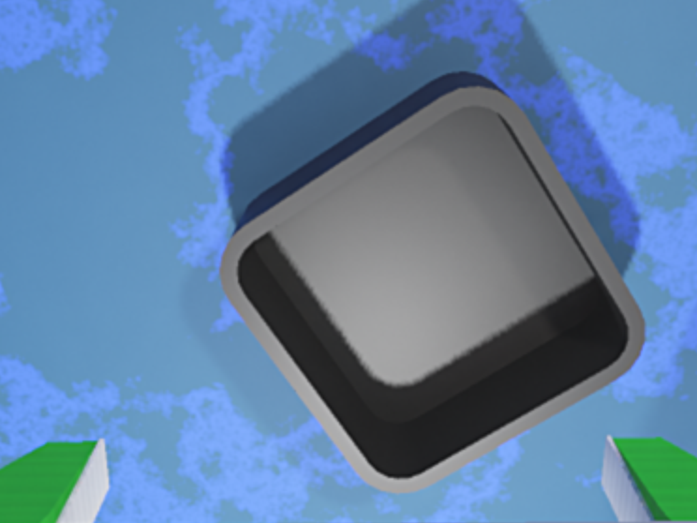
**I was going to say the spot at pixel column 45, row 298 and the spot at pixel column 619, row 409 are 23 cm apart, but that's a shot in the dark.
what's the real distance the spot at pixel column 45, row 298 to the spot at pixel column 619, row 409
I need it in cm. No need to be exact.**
25

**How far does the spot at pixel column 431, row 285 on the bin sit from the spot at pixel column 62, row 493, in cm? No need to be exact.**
29

